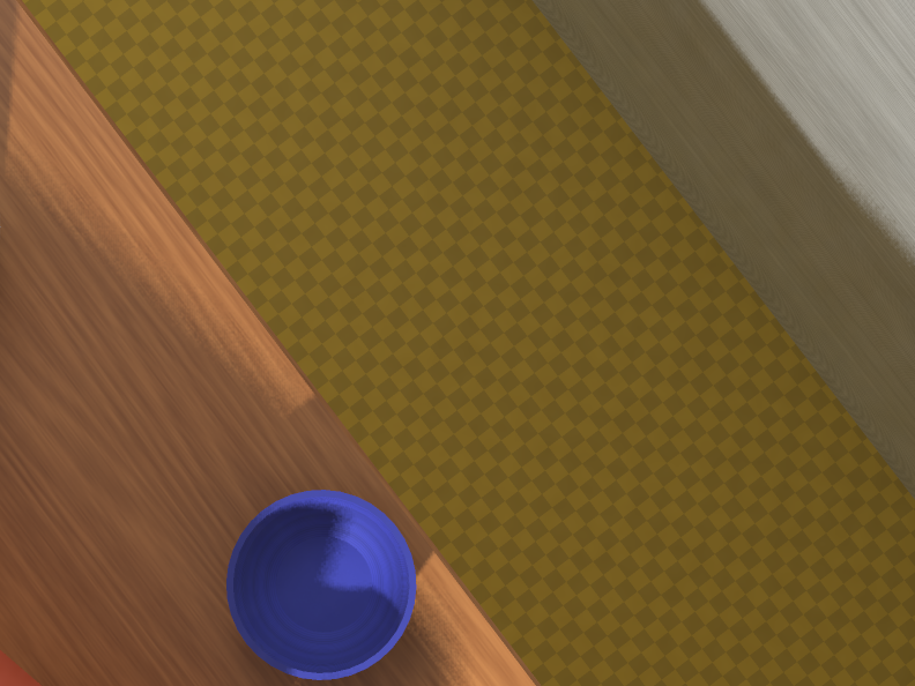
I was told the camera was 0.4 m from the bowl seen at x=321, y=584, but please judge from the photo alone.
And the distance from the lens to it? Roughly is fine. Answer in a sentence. It's about 1.2 m away.
